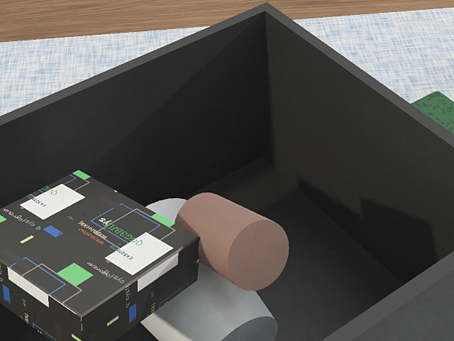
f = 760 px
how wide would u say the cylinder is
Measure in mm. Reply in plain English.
Measured across, the cylinder comes to 32 mm.
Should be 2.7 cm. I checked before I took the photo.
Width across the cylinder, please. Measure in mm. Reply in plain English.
In reality, the cylinder is 27 mm wide.
